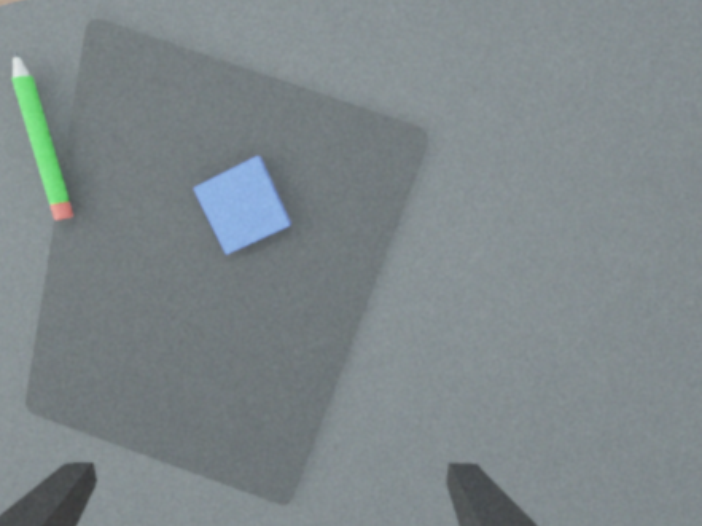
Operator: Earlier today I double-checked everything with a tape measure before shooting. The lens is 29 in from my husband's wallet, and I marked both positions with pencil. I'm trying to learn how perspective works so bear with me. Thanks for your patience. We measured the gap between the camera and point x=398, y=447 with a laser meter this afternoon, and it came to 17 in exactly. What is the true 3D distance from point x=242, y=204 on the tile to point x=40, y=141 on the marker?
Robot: About 6.5 in
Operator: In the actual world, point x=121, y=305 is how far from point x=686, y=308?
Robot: About 17.8 in
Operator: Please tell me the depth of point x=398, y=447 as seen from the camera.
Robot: 17 in
